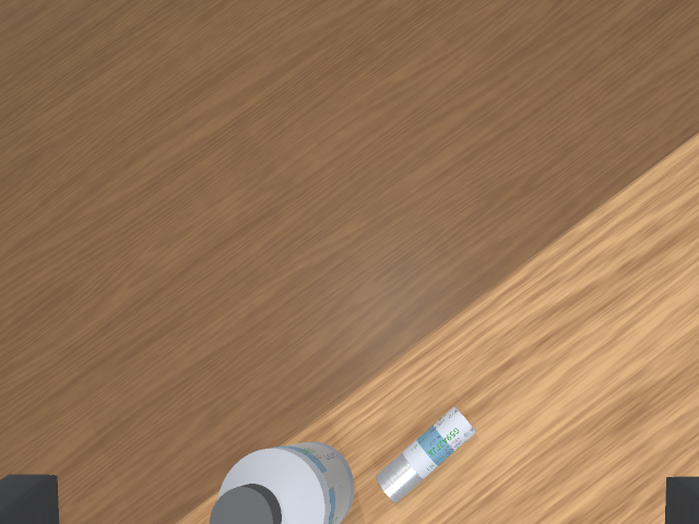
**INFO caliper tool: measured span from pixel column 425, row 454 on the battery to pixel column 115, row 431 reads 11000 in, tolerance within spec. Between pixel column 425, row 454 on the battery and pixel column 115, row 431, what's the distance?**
About 35.6 in, going by the photo. Is 11000 in a typo?

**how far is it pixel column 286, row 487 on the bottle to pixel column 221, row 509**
1.3 in.

